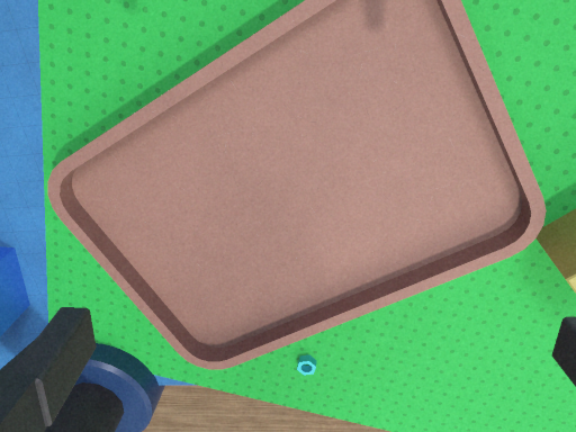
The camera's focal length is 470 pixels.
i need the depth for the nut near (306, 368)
35.3 cm.
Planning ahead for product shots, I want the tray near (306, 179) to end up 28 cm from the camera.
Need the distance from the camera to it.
28.2 cm.
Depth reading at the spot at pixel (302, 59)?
25.1 cm.
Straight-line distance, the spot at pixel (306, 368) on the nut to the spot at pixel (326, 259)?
9.8 cm.
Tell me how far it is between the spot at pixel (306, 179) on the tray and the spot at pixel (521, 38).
13.4 cm.
